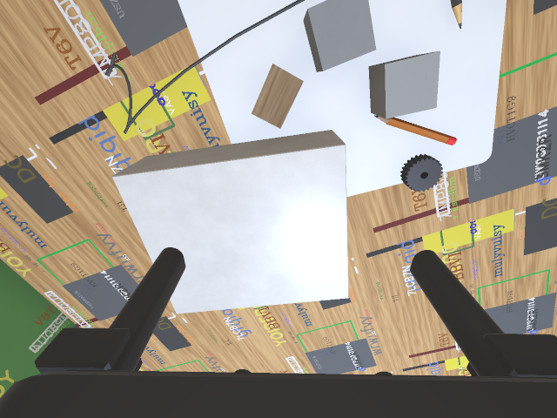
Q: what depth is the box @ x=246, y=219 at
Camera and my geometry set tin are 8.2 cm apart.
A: The z-distance from the camera to the box @ x=246, y=219 is 29 cm.
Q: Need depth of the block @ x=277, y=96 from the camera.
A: In camera coordinates, the block @ x=277, y=96 has a depth of 27.3 cm.
